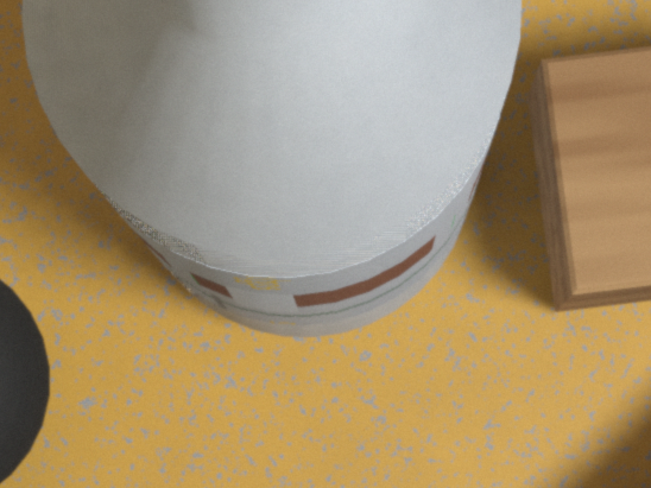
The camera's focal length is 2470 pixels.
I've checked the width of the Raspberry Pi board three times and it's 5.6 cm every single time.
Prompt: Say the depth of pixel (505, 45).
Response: 37 cm

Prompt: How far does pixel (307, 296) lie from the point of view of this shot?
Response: 44.7 cm

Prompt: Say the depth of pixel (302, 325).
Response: 52.1 cm

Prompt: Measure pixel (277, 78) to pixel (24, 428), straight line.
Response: 20.5 cm

